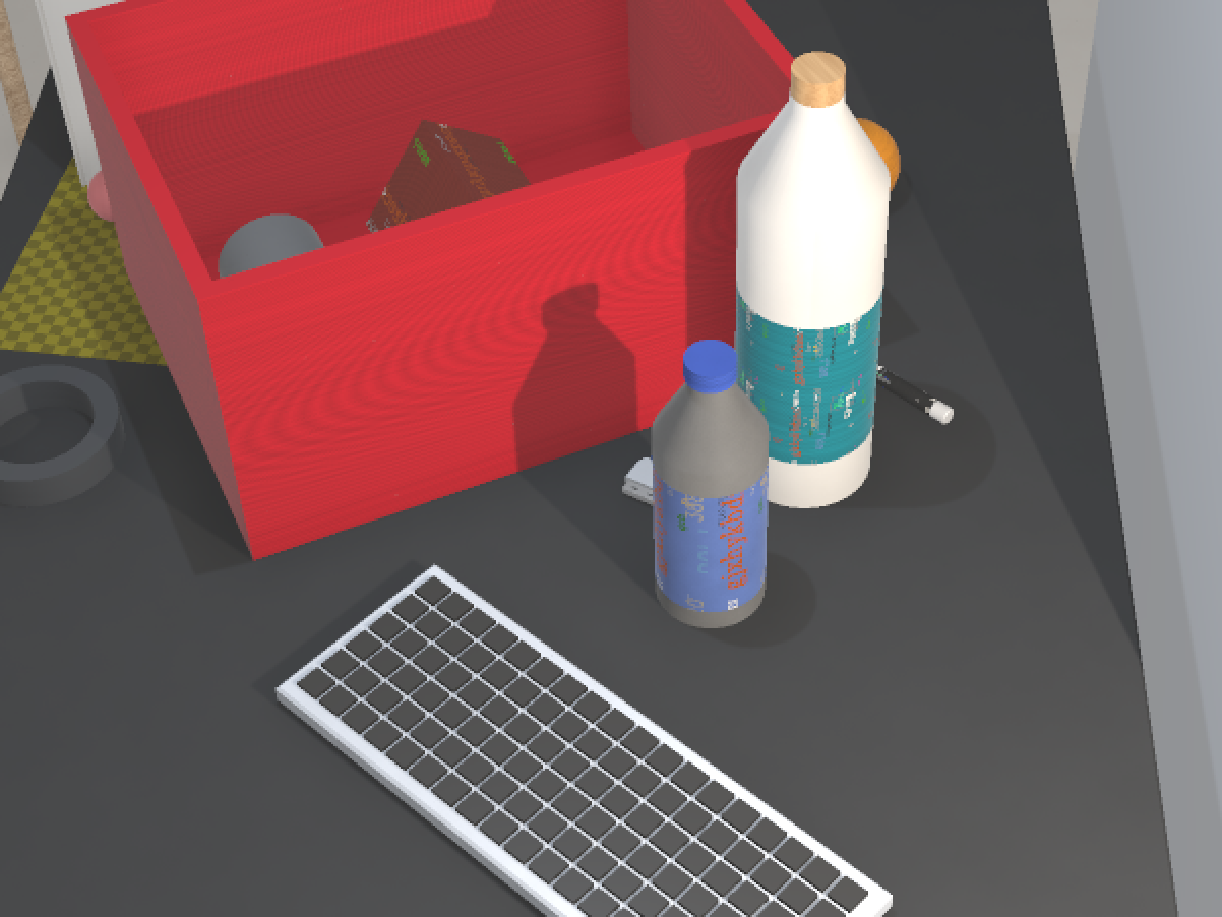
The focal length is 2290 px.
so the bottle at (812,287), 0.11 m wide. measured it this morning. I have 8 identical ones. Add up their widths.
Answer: 0.88 m.
